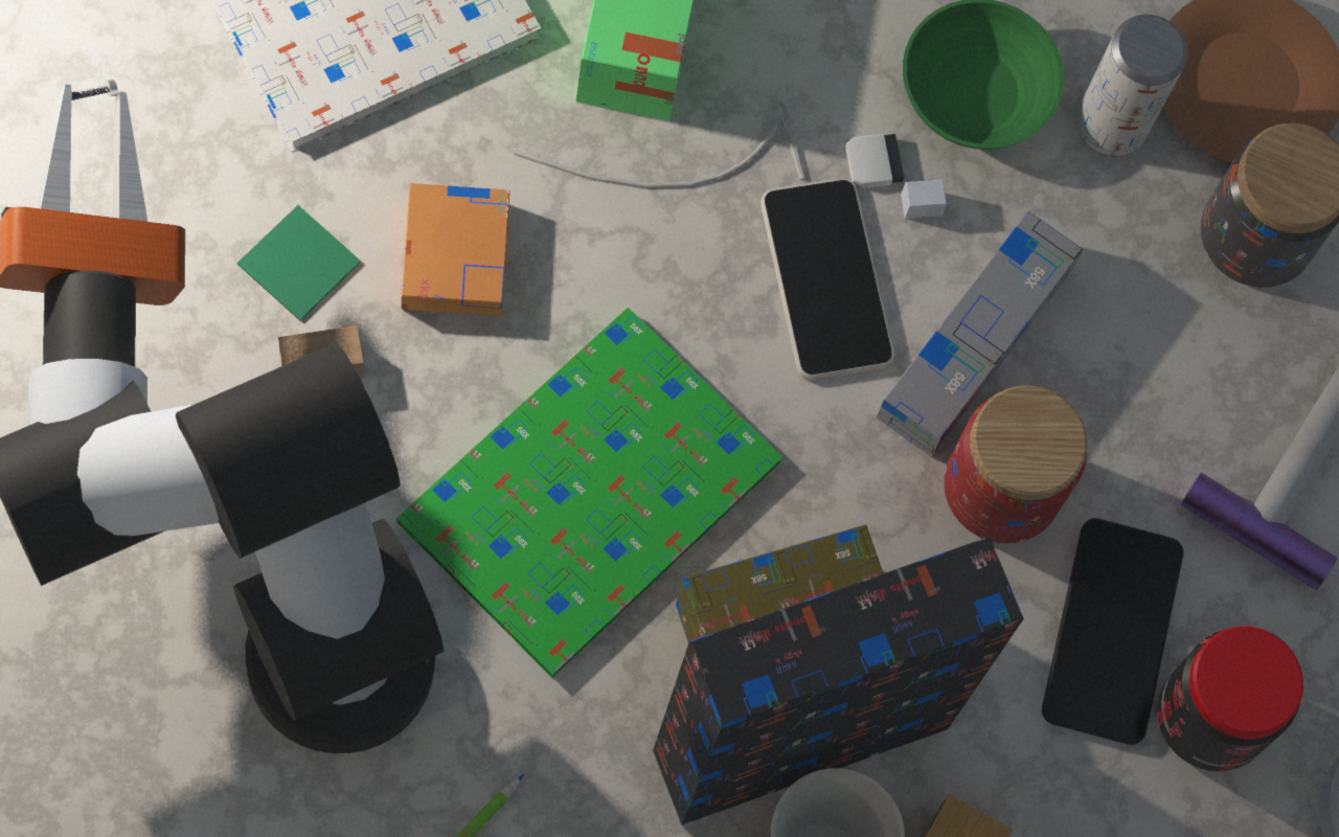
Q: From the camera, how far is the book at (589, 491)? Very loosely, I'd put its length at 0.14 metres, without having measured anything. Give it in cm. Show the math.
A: Actual size ≈ 22.3 cm
Endpoints: (473, 598), (703, 381)
Apparent size = √((703 - 473)² + (598 - 381)²) = 316 px
Focal length ≈ 3360 px
Distance = focal length × actual size / apparent size = 3360 × 22.3 / 316 = 237.1 cm
